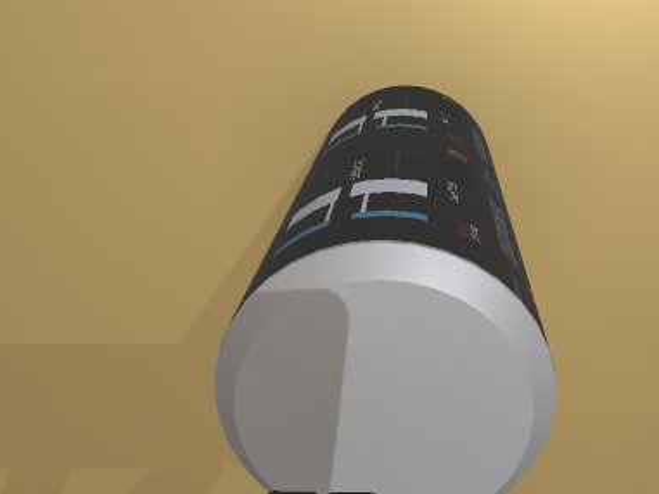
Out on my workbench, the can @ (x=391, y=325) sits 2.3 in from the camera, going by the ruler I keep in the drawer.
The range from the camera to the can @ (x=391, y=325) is 2.3 in.
